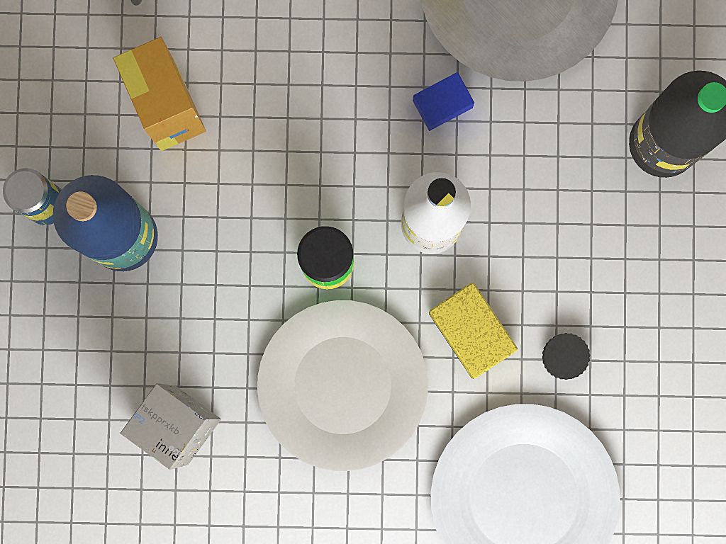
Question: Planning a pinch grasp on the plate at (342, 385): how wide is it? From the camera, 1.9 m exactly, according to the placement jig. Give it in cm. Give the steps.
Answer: Depth ≈ 190.0 cm (given)
Edges: (257, 385), (427, 385)
Span in pixels = 427 - 257 = 170 px
Focal length ≈ 1700 px
Physical span = depth · span in pixels / focal length = 190.0 · 170 / 1700 = 19.0 cm
